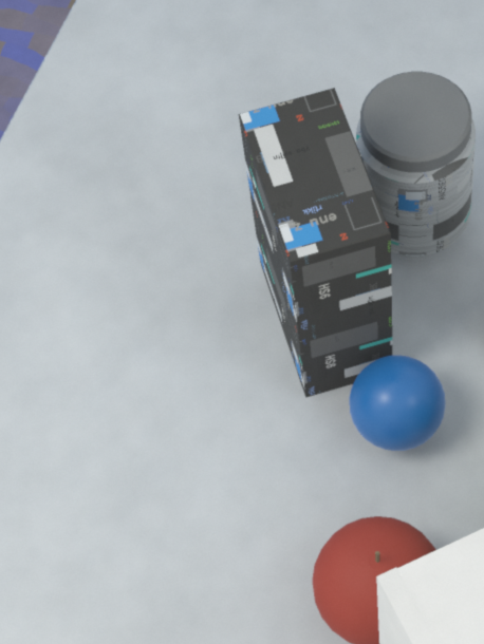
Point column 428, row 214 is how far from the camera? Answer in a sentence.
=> It's about 1.031 meters away.
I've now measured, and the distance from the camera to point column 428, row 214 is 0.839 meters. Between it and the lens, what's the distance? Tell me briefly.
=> 0.839 meters from the camera.
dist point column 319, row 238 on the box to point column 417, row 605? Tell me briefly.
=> Straight line: 0.195 meters.
